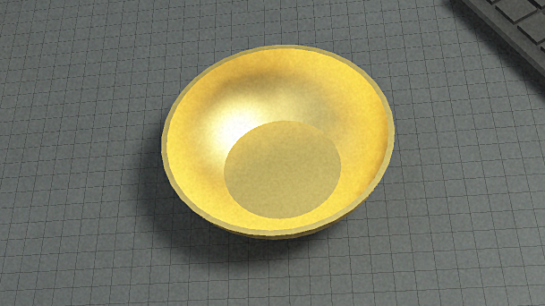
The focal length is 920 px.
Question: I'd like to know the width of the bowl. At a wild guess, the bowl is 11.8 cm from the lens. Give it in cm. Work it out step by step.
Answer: Distance ≈ 47.4 cm
Edges: (162, 142), (393, 142)
Apparent size = 393 − 162 = 231 px
Physical size = distance × apparent size ÷ focal length = 47.4 × 231 ÷ 920 = 11.9 cm
